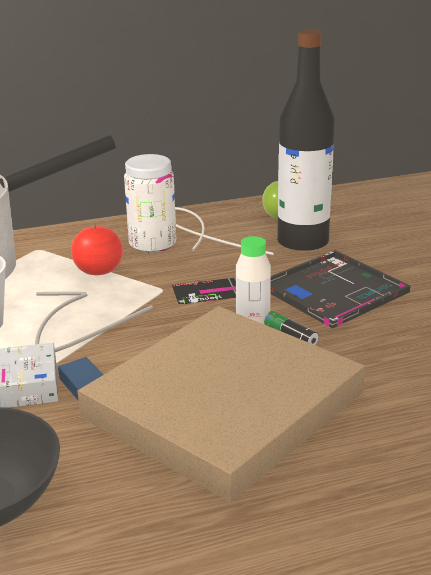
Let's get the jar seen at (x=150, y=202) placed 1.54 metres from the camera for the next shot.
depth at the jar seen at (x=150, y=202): 1.22 metres
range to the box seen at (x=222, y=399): 0.89 metres
